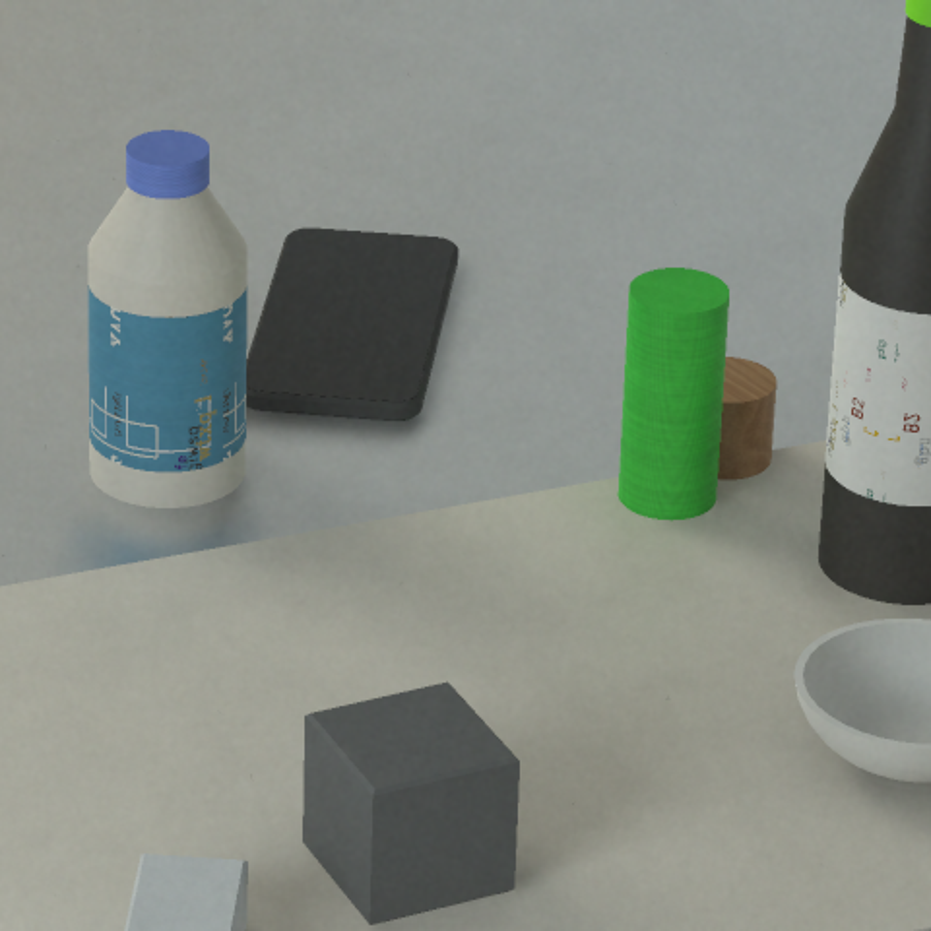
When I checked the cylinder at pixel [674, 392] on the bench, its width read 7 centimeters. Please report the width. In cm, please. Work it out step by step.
Actual size: about 7.0 cm (as stated)
There's nothing to calculate: the width is 7.0 cm.
